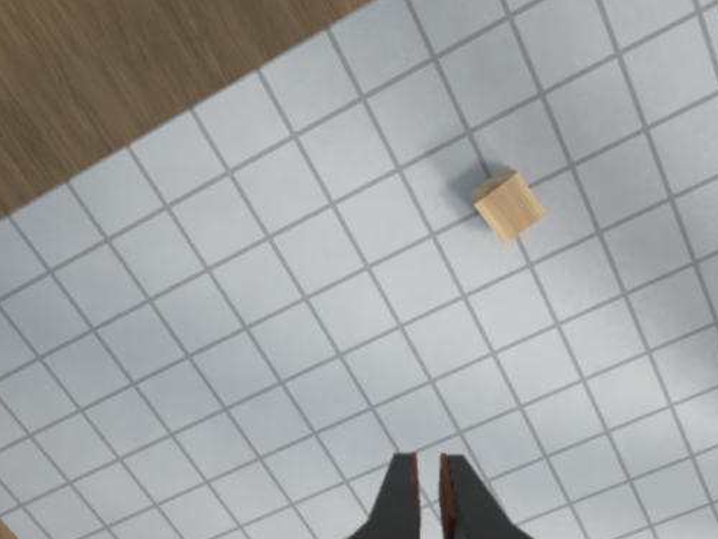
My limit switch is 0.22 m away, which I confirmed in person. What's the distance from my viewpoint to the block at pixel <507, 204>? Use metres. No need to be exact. 0.35 m.
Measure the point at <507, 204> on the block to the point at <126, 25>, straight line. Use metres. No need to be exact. 0.85 m.
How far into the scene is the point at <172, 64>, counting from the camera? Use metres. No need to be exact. 0.97 m.
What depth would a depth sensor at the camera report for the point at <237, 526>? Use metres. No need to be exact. 0.48 m.
